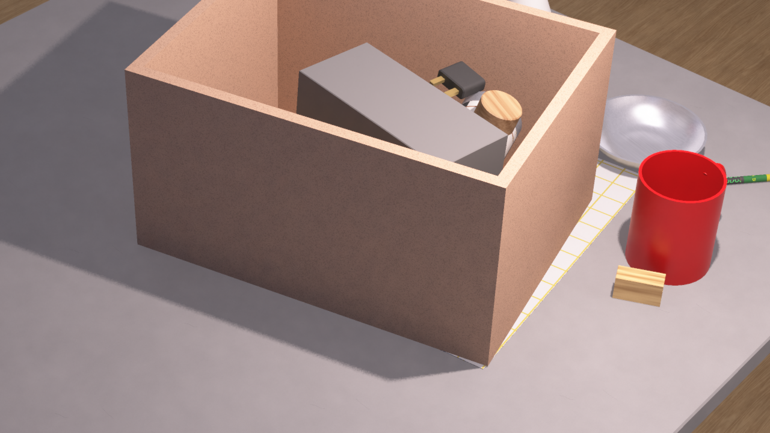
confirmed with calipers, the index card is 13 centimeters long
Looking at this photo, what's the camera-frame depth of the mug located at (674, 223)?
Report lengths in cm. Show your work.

True size ≈ 14.1 cm
Edge pixels: (664, 284), (687, 151)
Apparent size = √((687 - 664)² + (284 - 151)²) = 135 px
Focal length ≈ 1660 px
Depth = focal length × true size / apparent size = 1660 × 14.1 / 135 = 173.4 cm
